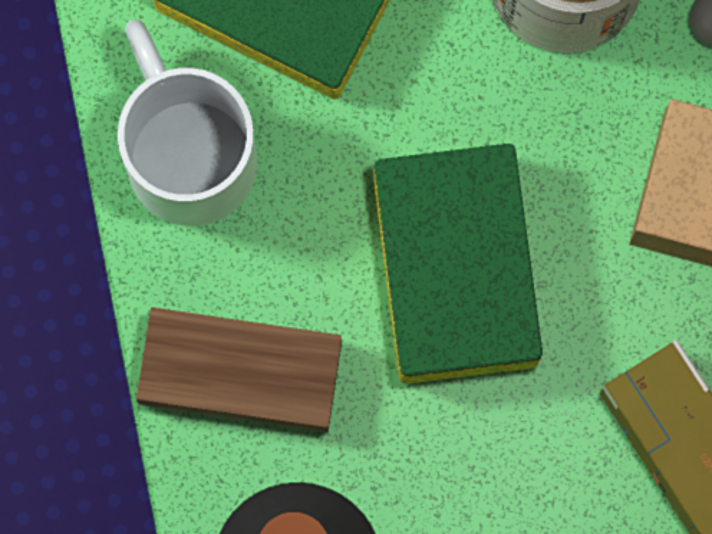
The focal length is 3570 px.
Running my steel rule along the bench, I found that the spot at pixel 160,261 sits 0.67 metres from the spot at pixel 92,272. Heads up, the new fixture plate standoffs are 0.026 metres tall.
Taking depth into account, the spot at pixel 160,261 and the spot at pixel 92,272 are 0.67 metres apart.
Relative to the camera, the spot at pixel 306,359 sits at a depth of 1.38 metres.
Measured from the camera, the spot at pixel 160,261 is 1.4 metres away.
